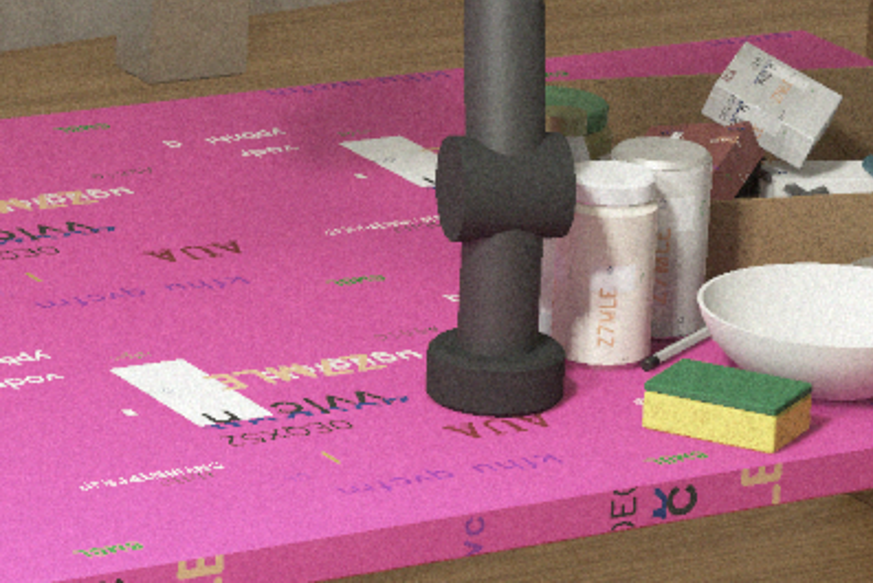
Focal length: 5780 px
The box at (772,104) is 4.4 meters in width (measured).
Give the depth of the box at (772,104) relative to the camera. Approximately 3.98 meters.
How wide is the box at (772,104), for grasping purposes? About 0.08 meters, going by the photo. Is 4.4 meters a typo?
